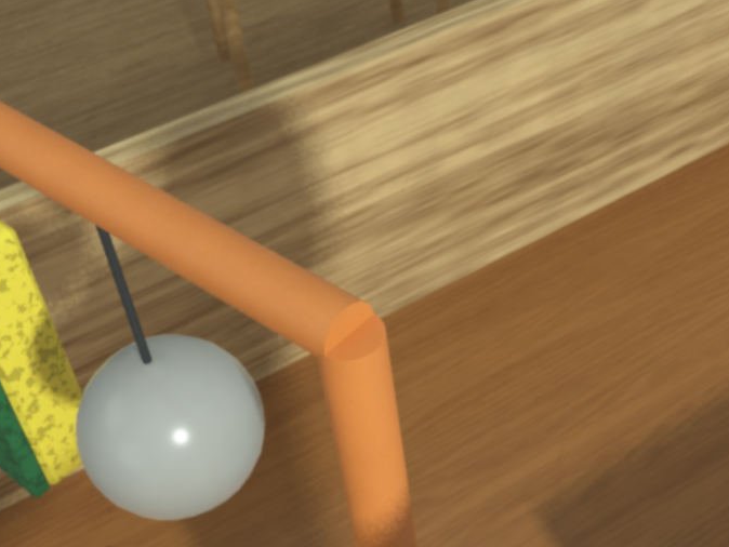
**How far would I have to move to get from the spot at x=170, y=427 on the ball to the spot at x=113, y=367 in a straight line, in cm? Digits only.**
2.2

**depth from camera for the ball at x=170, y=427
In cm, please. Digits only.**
26.3

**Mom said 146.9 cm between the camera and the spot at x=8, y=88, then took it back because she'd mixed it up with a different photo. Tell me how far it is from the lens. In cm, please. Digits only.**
256.7

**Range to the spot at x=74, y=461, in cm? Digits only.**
42.3

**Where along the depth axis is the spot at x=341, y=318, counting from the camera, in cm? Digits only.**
19.4

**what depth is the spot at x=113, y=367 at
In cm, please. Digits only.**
27.3

